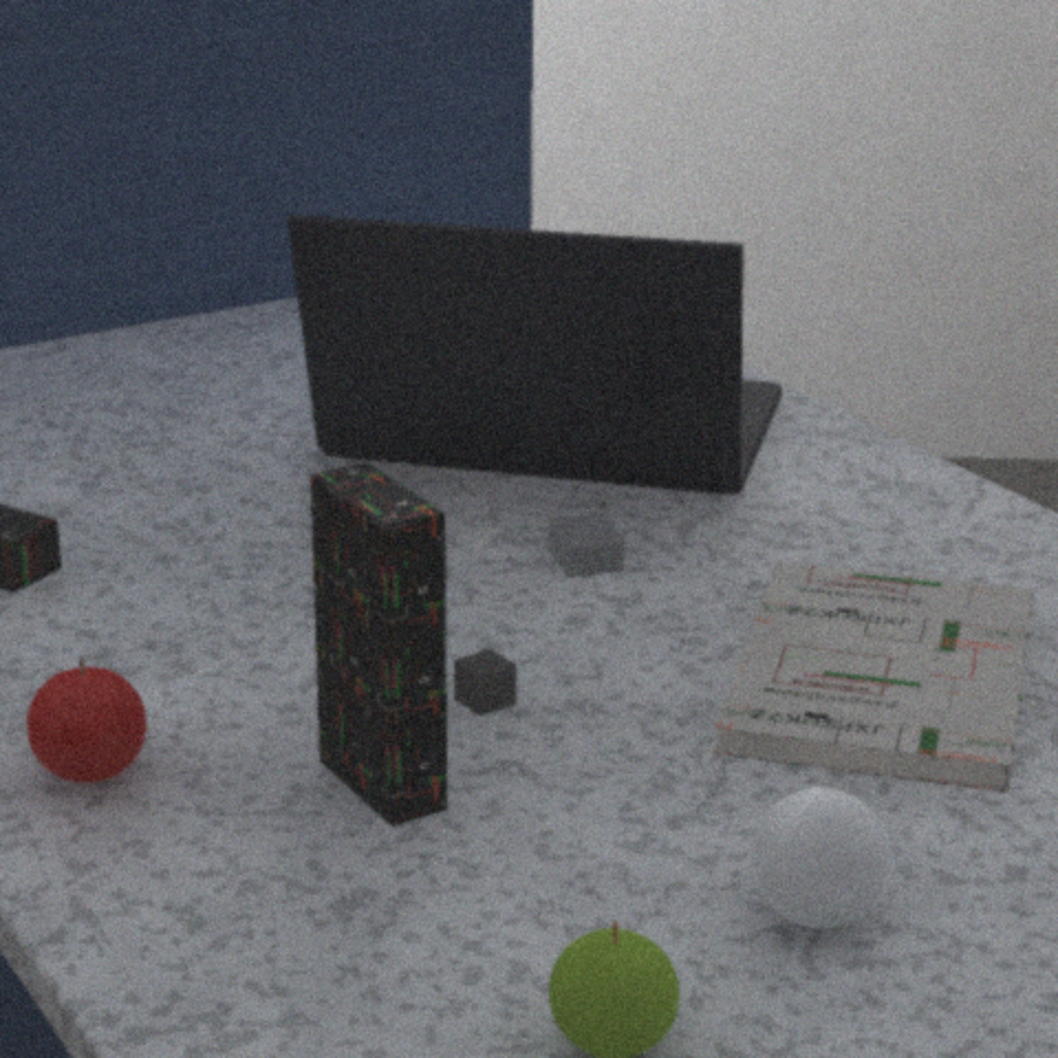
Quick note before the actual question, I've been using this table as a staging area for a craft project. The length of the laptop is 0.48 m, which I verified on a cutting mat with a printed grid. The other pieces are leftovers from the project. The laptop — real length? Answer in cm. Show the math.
True size: about 48.0 cm (given)
There's nothing to calculate: the length is 48.0 cm.
